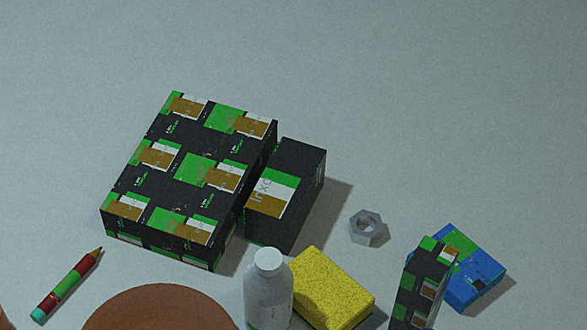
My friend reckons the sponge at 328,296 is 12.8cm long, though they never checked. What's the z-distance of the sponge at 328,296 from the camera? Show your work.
True span ≈ 10.9 cm
Opposite edges: (289, 263), (357, 325)
Span in pixels = √((357 - 289)² + (325 - 263)²) = 92 px
Focal length ≈ 850 px
Depth = focal length × true span / span in pixels = 850 × 10.9 / 92 = 100.7 cm
